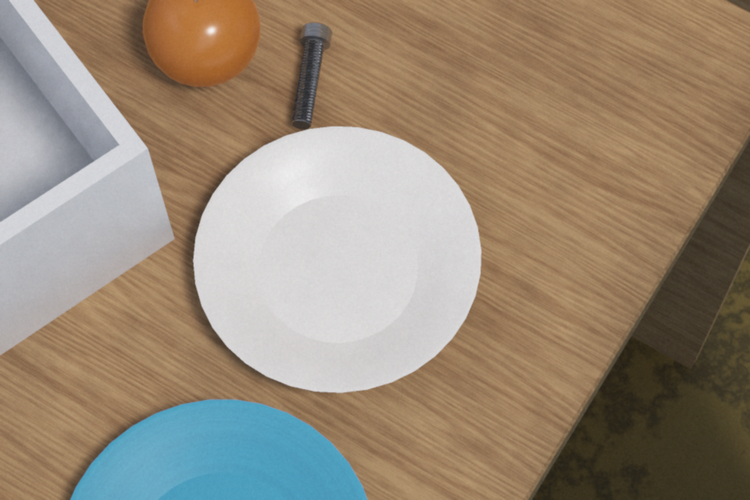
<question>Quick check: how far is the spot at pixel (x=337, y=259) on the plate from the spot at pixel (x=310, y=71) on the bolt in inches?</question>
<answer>4.7 inches.</answer>
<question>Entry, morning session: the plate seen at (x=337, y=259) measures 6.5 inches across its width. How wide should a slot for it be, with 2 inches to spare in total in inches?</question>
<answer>8.5 inches.</answer>
